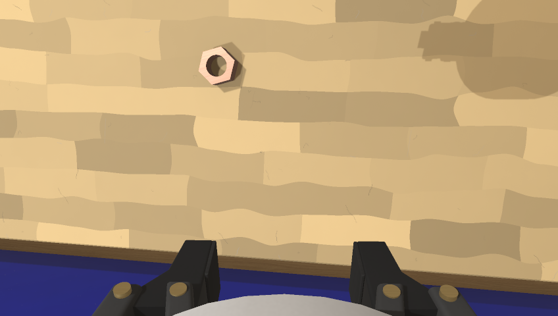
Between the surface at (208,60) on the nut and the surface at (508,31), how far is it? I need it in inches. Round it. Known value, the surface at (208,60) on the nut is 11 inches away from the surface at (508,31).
11 inches.
